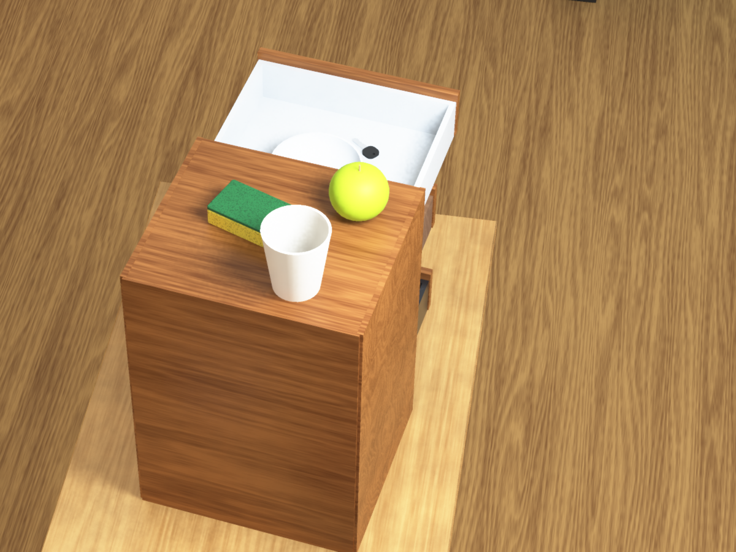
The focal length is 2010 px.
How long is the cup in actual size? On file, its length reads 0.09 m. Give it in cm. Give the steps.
Actual size = 9.0 cm, as given
There's nothing to calculate: the length is 9.0 cm.
